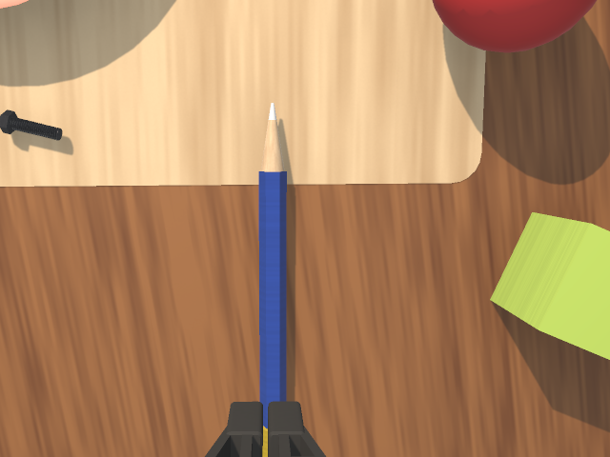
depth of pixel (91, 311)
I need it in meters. 0.213
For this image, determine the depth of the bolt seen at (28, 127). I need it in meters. 0.196
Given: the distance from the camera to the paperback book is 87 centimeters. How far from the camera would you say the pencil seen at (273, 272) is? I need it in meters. 0.205
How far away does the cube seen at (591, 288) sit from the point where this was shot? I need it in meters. 0.183
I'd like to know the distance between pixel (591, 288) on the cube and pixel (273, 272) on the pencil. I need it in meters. 0.112
